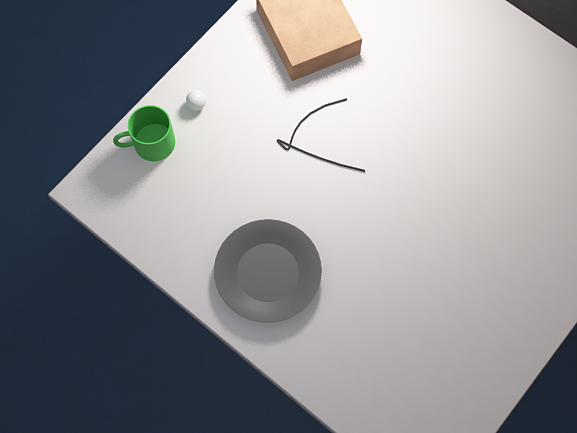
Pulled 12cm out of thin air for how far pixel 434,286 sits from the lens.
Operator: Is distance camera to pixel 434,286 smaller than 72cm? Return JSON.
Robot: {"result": false}
